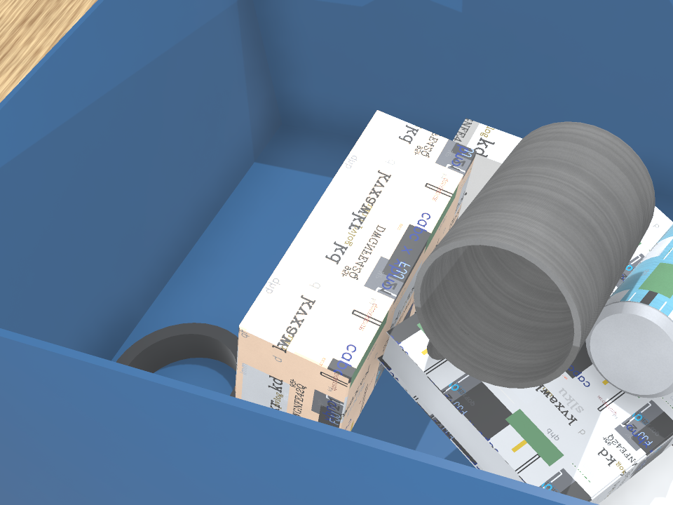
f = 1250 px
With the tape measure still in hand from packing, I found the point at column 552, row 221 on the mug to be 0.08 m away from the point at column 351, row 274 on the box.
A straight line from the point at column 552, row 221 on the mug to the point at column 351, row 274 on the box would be 0.08 m long.
